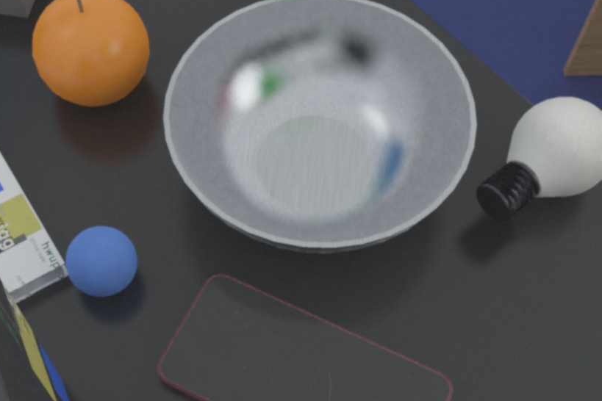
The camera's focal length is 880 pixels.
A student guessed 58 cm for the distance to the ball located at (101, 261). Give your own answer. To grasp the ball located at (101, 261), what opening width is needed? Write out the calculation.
Depth ~ 48.9 cm
Opposite edges: (76, 236), (126, 286)
Span in the image = sqrt((126 - 76)**2 + (286 - 236)**2) = 71 px
Actual span = depth * span in the image / focal length = 48.9 * 71 / 880 = 3.9 cm
